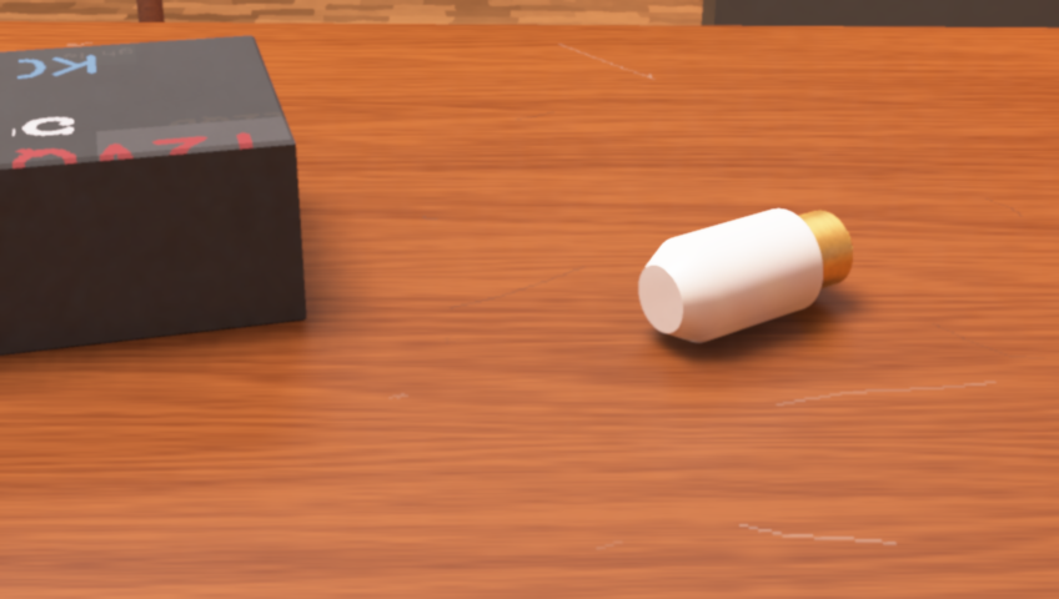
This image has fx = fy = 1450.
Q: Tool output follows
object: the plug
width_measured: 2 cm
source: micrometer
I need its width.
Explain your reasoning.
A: True span ≈ 2.0 cm (as stated)
So the width is 2.0 cm.
